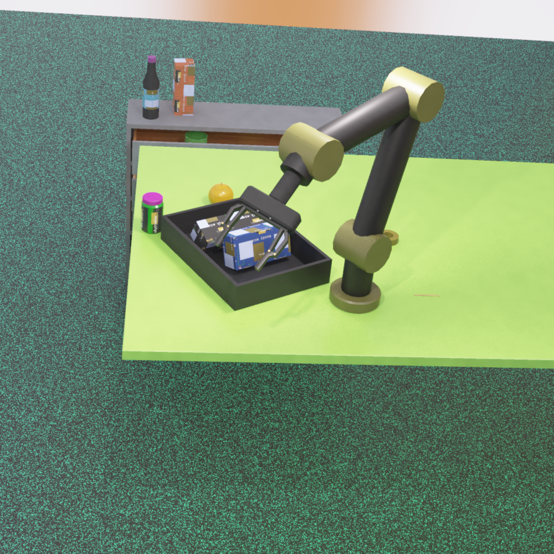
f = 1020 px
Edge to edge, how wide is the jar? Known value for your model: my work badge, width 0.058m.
0.06m
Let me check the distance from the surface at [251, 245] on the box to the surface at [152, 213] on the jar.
0.32m
